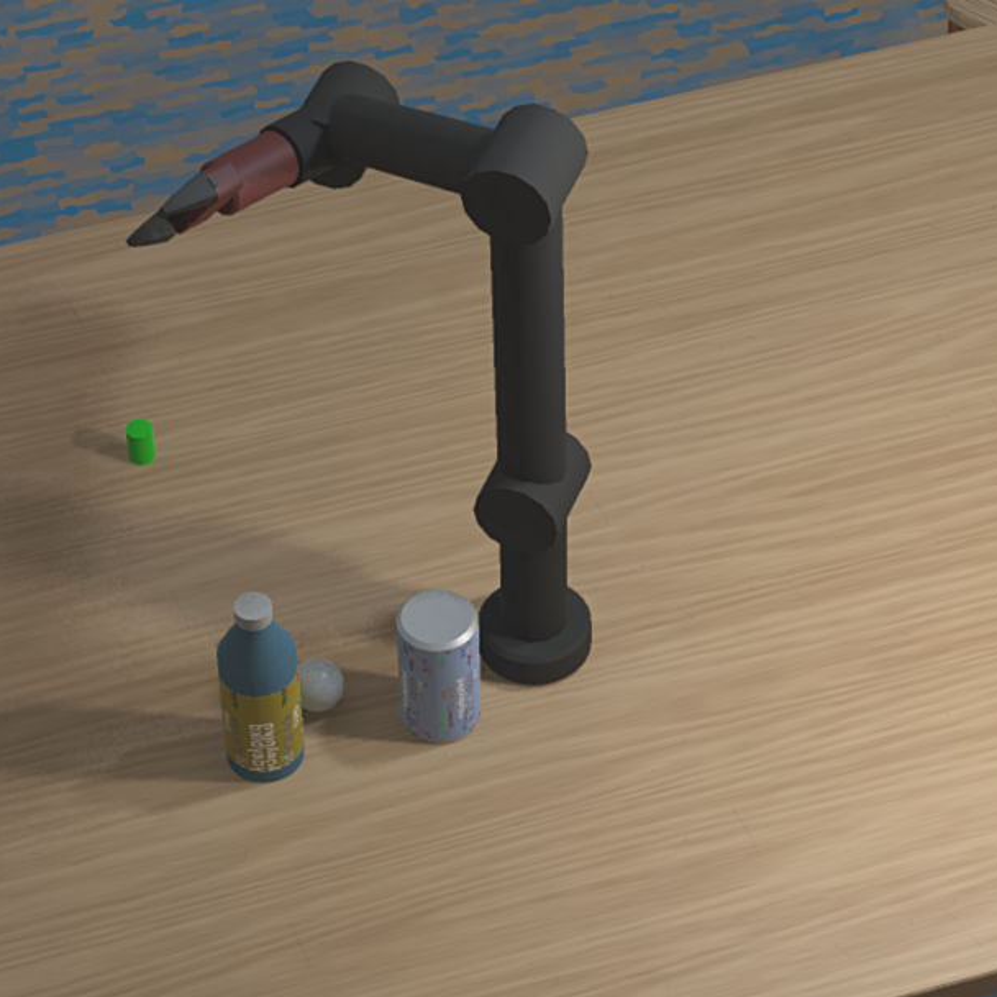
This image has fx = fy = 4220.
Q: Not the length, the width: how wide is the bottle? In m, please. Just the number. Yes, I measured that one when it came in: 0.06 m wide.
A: 0.06
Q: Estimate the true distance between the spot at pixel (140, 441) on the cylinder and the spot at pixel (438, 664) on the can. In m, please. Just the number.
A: 0.4
